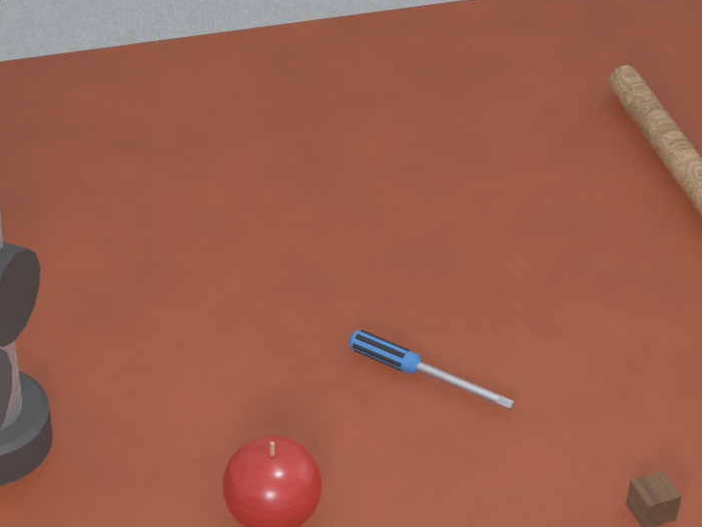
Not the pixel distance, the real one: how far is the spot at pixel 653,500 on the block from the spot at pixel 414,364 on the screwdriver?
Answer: roughly 0.189 m
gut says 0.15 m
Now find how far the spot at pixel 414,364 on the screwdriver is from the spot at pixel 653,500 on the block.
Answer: roughly 0.189 m
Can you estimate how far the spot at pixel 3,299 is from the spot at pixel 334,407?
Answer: roughly 0.253 m
